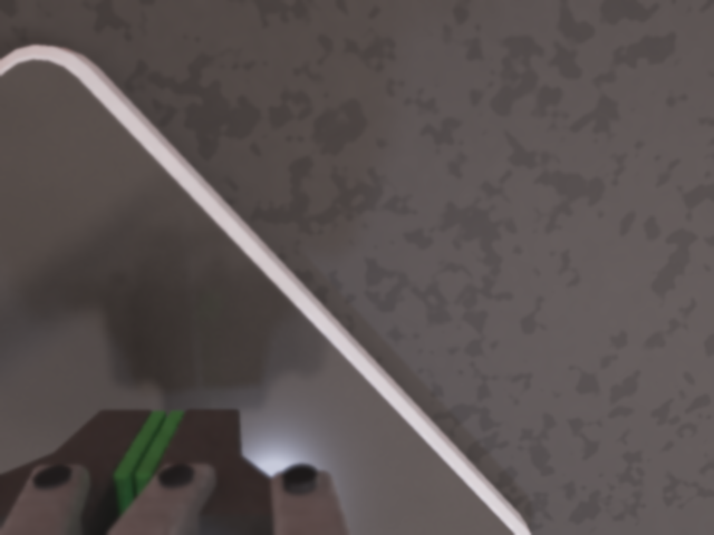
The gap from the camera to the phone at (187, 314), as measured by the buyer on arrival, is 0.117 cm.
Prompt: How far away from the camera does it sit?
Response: I think there's been a mix-up: it looks like 0.117m, not 0.117 cm.

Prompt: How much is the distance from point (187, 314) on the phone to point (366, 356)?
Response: 0.035m

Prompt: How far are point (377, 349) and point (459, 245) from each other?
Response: 0.027m

